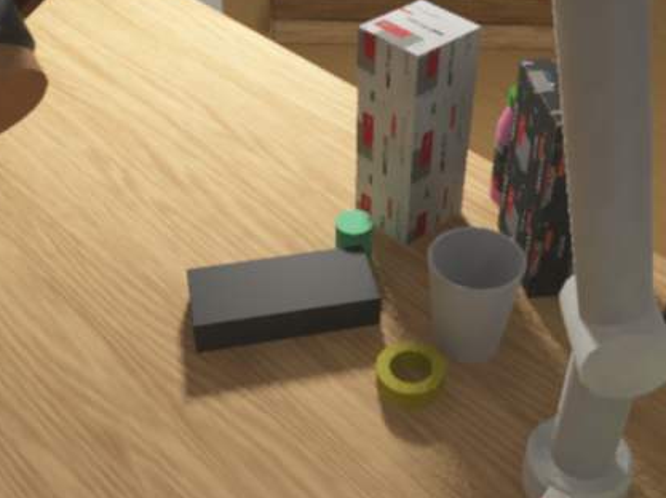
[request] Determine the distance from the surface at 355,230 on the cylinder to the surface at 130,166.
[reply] 26.8cm
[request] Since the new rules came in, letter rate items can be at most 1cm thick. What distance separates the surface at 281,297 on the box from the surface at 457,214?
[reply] 21.1cm
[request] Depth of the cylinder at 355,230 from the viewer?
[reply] 74cm
